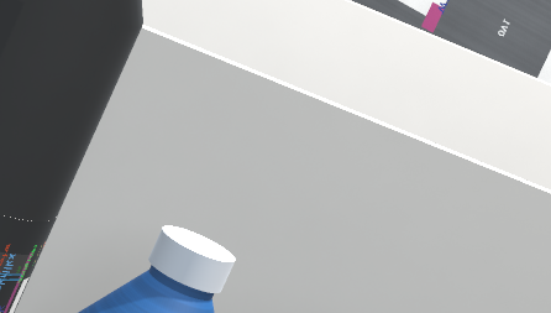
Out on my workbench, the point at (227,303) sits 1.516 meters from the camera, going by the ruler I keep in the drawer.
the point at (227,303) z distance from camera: 1.516 meters.
